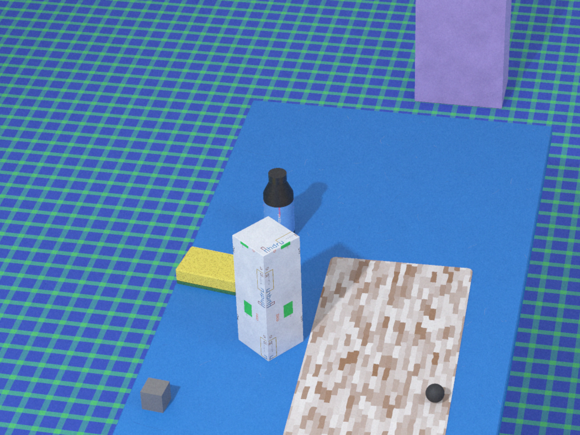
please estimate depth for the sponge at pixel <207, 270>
2.95 meters

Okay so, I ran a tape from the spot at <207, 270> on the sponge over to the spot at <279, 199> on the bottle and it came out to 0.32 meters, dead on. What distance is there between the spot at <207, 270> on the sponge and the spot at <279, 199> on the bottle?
0.32 meters

